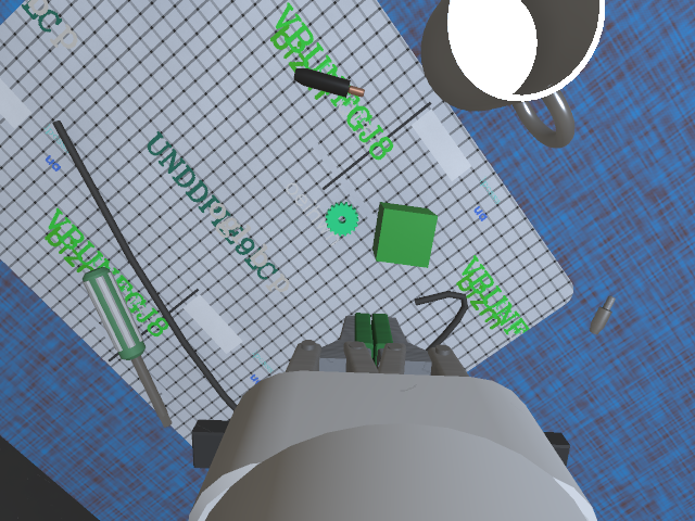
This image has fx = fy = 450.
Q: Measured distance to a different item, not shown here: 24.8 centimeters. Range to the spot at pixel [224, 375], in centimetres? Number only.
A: 36.8
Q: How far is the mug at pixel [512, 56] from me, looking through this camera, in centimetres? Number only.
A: 30.8
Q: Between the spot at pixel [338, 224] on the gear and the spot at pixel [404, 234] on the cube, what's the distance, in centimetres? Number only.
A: 5.1
